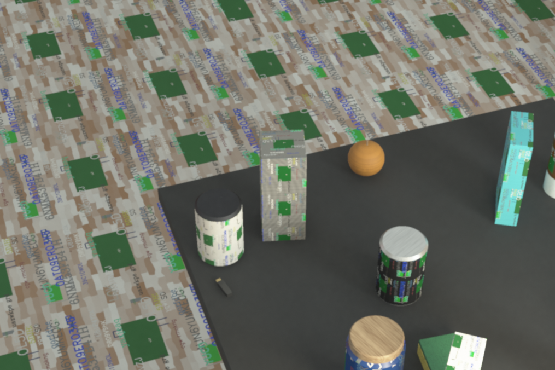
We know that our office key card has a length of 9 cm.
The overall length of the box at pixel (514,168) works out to 19 cm.
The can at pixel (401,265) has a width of 7 cm.
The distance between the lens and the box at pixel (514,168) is 178 cm.
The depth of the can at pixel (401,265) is 168 cm.
